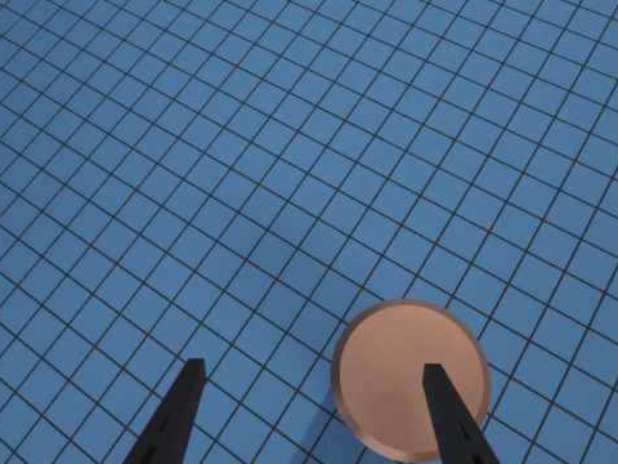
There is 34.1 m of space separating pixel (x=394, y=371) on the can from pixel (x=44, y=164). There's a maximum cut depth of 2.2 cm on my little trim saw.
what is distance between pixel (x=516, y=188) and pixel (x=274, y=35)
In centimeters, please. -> 24 cm.
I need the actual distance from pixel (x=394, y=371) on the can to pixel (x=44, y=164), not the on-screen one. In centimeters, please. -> That 34.1 m doesn't fit this picture. I'd estimate 34.1 cm.
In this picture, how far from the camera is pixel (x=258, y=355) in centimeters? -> 32.5 cm.
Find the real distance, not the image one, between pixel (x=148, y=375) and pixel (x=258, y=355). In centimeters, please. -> 7.7 cm.
